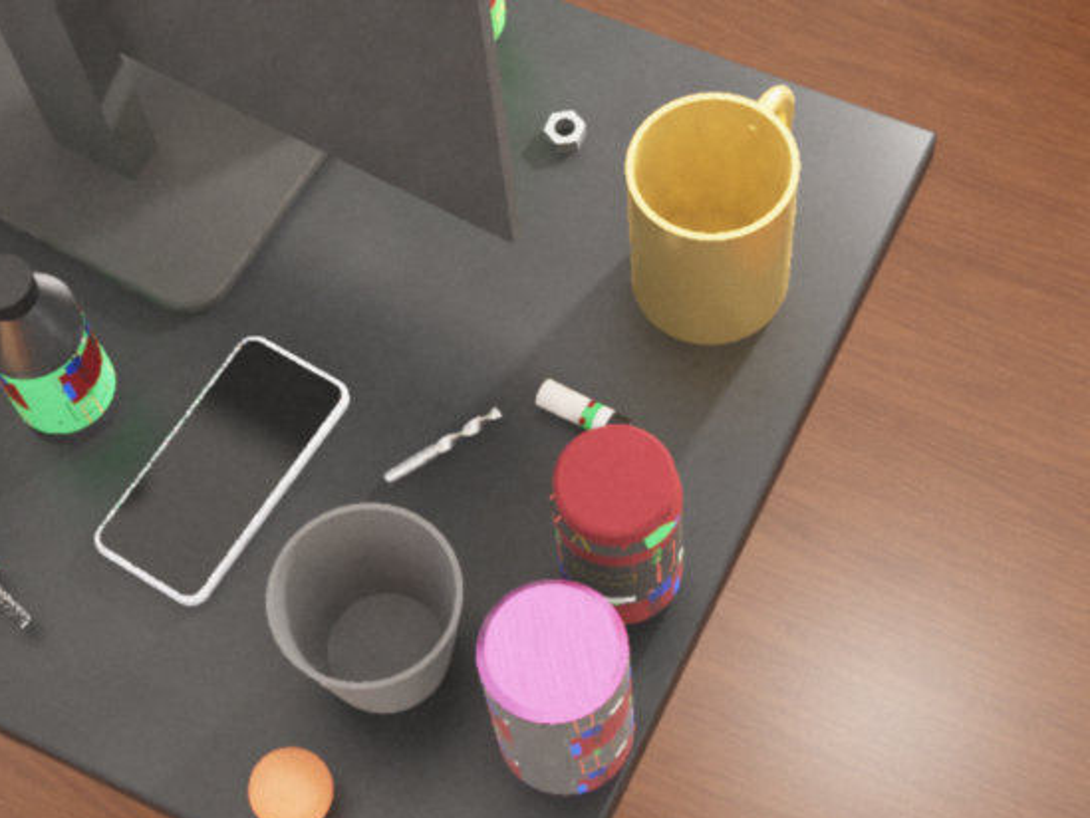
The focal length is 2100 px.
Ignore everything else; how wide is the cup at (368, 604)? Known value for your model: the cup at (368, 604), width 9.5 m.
That 9.5 m doesn't fit this picture. I'd estimate 9.5 cm.

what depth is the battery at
Approx. 107.3 cm.

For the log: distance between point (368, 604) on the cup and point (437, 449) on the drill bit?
Approx. 9 cm.

